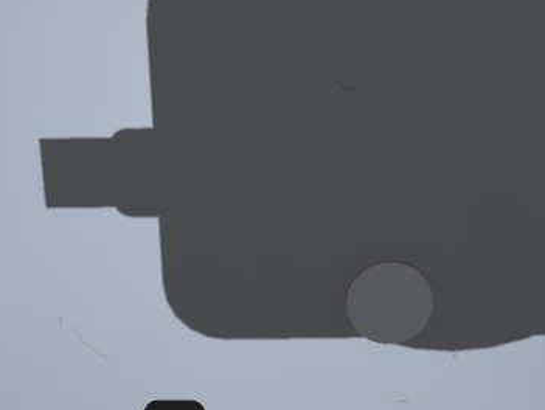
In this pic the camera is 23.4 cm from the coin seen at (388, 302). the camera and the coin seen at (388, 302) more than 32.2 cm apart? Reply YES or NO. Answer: NO
